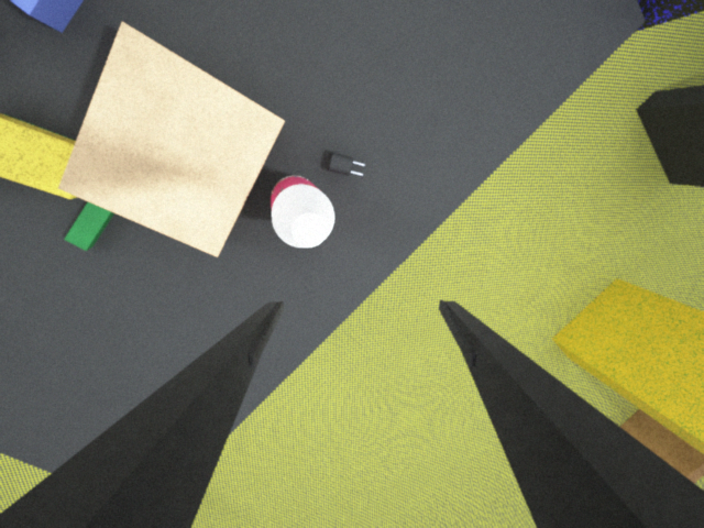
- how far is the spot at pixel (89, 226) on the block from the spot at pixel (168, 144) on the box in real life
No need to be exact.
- 16 cm
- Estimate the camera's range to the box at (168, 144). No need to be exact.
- 35 cm
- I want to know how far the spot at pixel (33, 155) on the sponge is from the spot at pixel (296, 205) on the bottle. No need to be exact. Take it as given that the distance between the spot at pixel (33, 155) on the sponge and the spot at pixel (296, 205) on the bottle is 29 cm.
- 29 cm
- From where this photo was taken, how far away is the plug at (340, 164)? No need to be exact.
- 45 cm
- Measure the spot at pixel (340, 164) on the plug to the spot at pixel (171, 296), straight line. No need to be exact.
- 29 cm
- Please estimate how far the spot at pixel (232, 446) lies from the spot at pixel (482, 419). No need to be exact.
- 128 cm
